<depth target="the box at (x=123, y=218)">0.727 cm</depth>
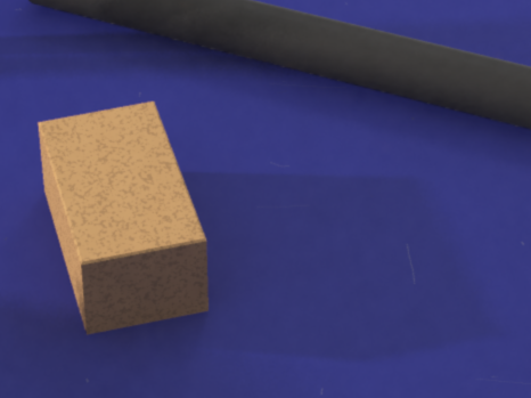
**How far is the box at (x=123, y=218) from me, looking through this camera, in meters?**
0.727 cm can't be right. It looks like about 0.727 m.

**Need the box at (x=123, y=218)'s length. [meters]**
0.088 m

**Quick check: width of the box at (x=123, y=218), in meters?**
0.053 m

